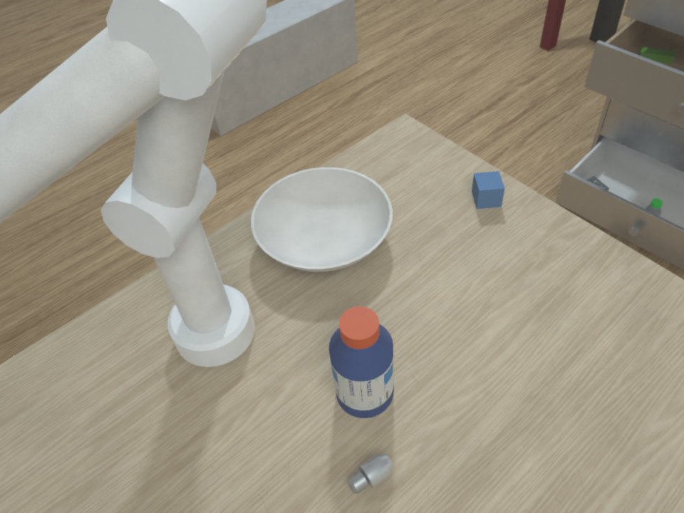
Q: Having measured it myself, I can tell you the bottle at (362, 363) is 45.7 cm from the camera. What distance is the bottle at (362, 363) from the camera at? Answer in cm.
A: No need to estimate: it's 45.7 cm.
